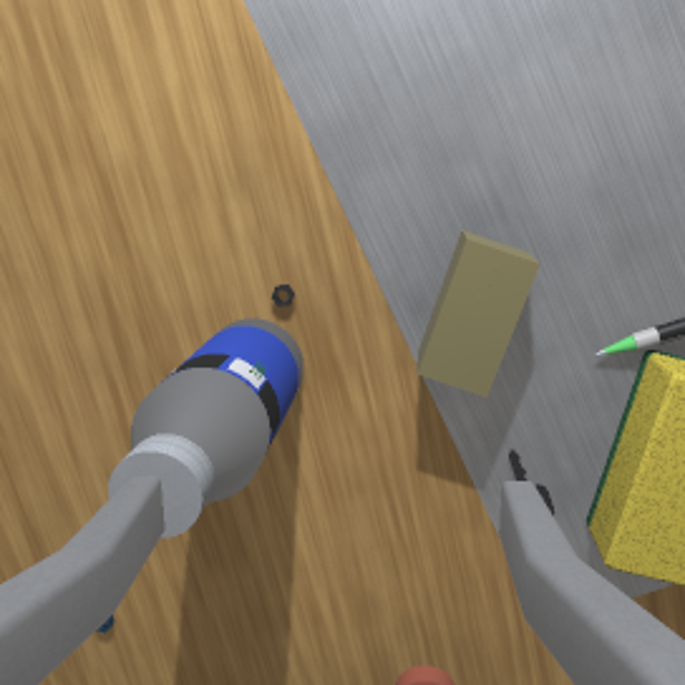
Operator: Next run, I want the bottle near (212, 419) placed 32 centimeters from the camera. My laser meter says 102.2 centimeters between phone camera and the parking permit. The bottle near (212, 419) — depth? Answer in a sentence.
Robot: The camera is 23.3 centimeters from the bottle near (212, 419).
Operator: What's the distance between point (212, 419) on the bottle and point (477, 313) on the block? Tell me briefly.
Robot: About 12 centimeters apart.
